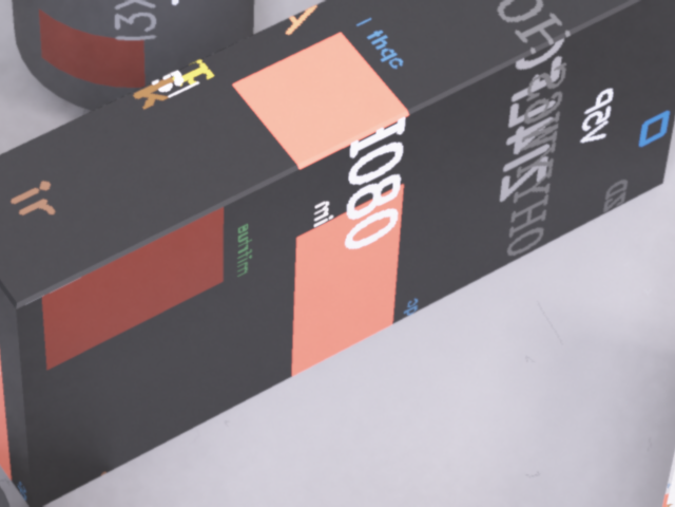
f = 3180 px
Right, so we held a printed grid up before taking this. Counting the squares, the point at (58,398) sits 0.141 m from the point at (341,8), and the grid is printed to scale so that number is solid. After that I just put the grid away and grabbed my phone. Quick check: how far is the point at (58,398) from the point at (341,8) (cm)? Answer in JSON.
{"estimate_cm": 14.1}
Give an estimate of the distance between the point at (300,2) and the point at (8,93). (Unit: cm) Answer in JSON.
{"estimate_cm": 10.5}
